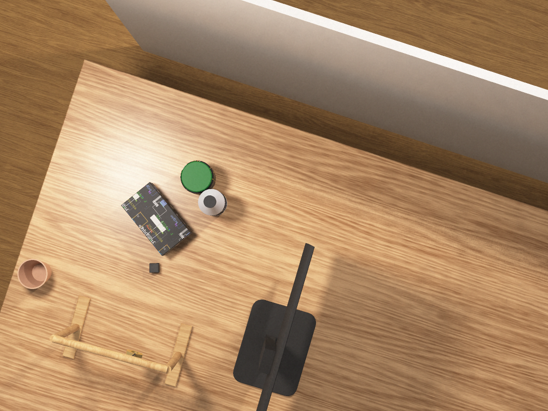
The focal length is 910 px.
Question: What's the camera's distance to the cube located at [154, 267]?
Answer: roughly 7.6 ft

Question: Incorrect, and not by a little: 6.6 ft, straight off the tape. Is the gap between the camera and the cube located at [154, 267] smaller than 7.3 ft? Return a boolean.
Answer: true

